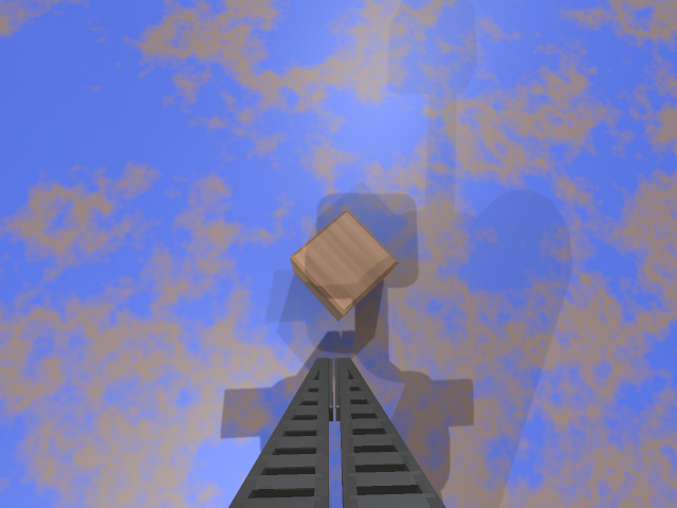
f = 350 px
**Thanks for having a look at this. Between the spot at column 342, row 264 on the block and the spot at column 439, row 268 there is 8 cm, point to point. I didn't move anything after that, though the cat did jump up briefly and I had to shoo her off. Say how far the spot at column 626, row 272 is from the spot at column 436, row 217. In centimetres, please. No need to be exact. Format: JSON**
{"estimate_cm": 14}

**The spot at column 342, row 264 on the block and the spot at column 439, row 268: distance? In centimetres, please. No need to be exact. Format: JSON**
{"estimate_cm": 8}

